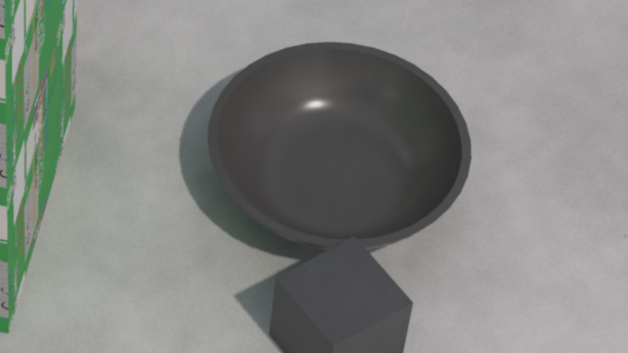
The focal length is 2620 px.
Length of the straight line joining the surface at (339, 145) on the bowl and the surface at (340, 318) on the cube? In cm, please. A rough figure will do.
Roughly 9 cm

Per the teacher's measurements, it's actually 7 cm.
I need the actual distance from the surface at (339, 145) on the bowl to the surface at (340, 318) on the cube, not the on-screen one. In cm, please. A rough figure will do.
7 cm

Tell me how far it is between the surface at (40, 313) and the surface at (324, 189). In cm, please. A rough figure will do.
Roughly 8 cm

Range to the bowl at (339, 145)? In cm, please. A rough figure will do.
Roughly 65 cm

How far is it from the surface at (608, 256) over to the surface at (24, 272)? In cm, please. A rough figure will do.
Roughly 14 cm

